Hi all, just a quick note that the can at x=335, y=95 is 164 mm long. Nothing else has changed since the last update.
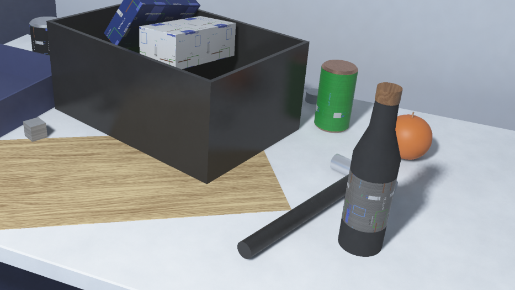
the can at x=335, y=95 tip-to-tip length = 164 mm
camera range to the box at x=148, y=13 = 1279 mm
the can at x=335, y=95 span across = 80 mm
